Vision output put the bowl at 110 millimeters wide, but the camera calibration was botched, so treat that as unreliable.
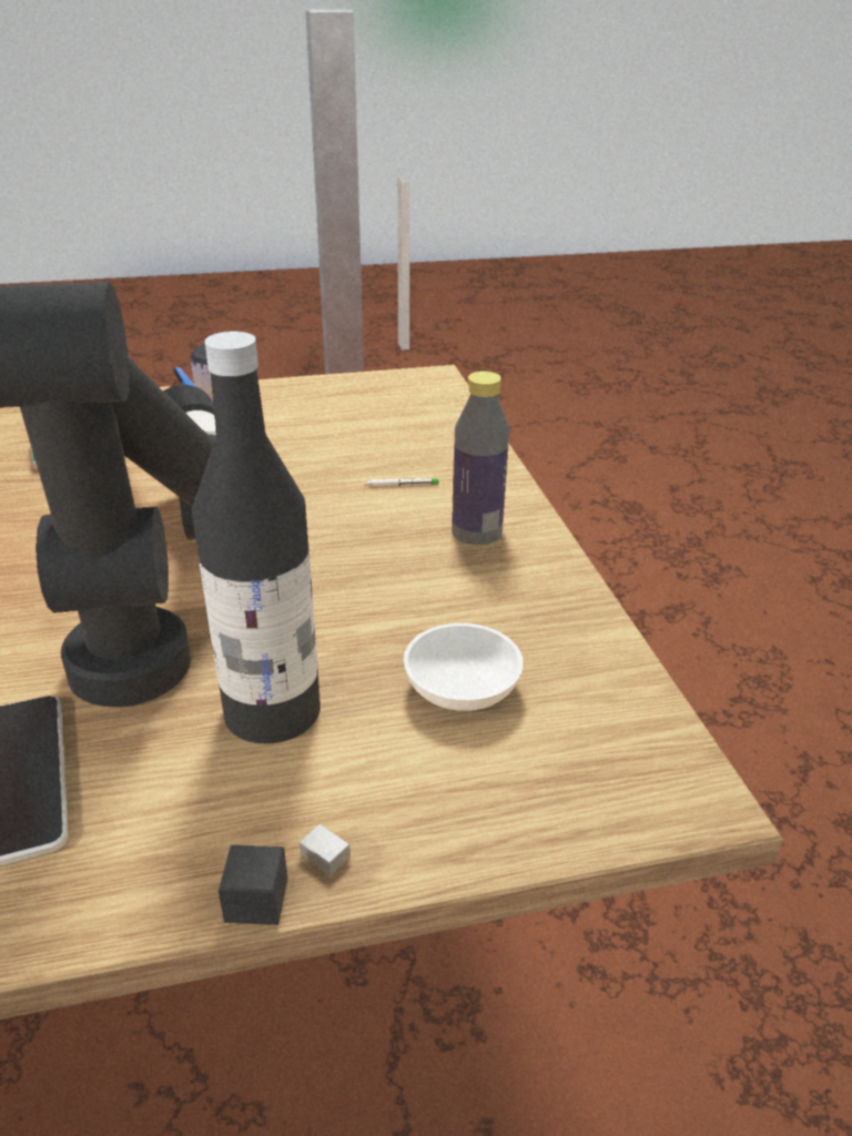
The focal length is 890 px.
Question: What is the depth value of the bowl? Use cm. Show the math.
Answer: Actual size ≈ 9.4 cm
Edges: (405, 667), (521, 667)
Size in the image = 521 - 405 = 116 px
Depth = focal length * actual size / size in the image = 890 * 9.4 / 116 = 72.1 cm
